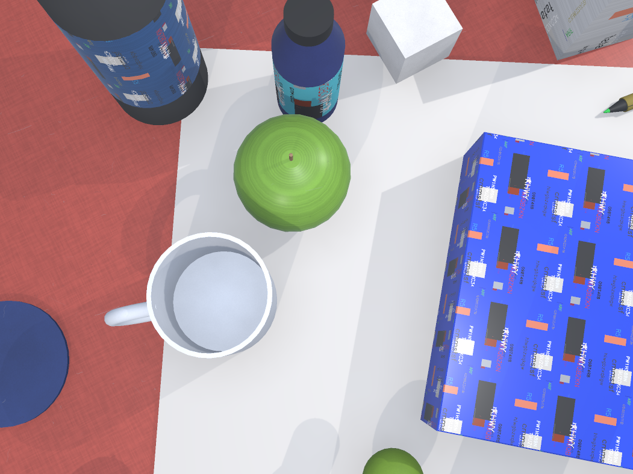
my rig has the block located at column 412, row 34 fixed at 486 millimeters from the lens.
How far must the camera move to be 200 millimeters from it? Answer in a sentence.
That would be 286 millimeters.

